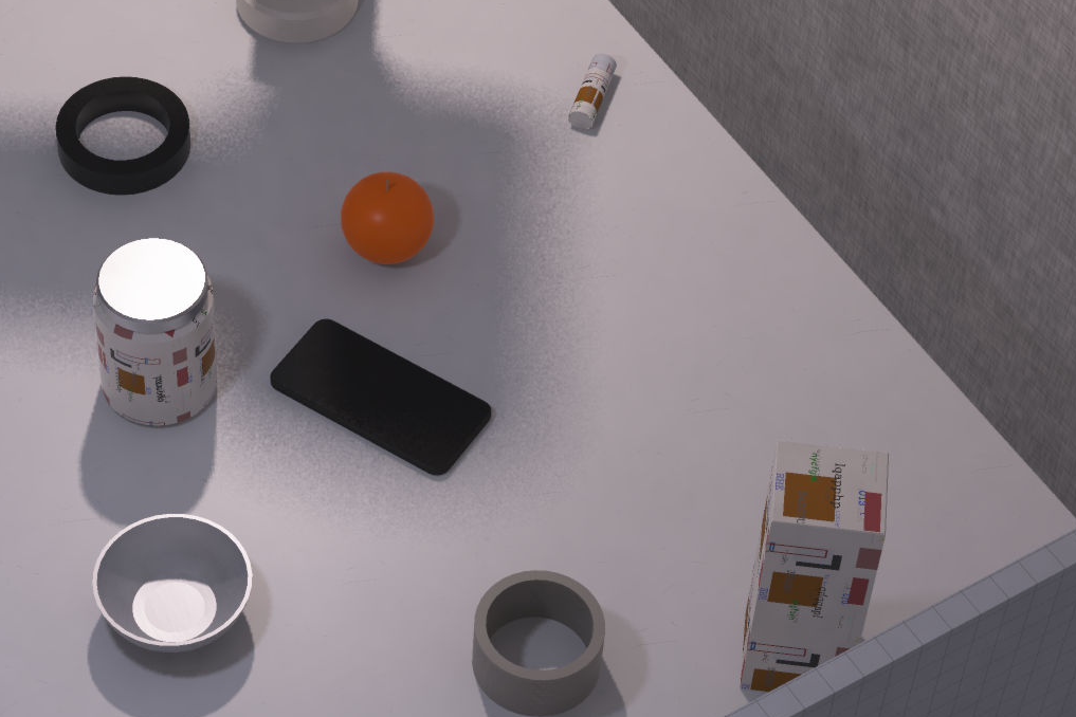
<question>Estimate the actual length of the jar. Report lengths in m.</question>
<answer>Maybe 0.14 meters.</answer>
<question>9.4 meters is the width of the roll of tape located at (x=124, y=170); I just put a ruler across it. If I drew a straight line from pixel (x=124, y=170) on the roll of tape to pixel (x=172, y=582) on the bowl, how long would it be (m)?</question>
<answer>Just about 0.39 meters.</answer>
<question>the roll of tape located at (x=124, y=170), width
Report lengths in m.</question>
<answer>Roughly 0.11 meters. The 9.4 meters figure must have the wrong number or unit.</answer>
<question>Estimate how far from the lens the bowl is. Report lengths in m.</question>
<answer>Around 2.25 meters.</answer>
